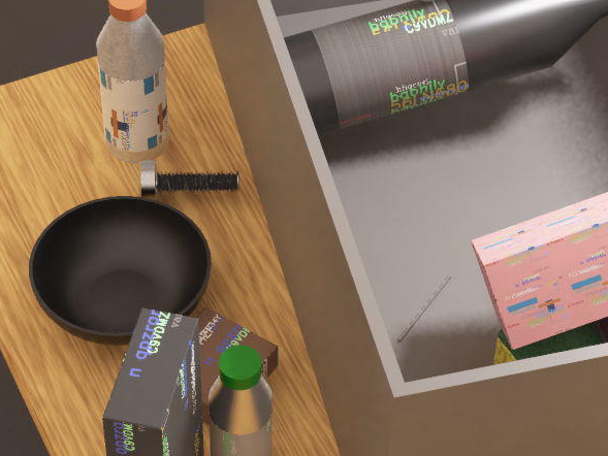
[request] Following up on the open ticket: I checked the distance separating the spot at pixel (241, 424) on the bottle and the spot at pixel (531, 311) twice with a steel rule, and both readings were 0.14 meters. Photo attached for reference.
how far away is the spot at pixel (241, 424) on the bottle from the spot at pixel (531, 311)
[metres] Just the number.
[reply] 0.14
